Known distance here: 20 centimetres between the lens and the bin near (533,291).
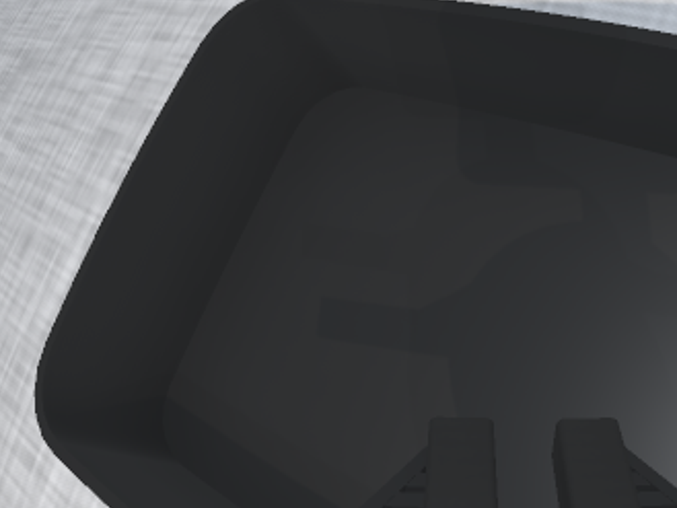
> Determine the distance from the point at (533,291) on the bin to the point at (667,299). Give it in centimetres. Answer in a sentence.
It comes to 4 centimetres.
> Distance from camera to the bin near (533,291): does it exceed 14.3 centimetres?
Yep.
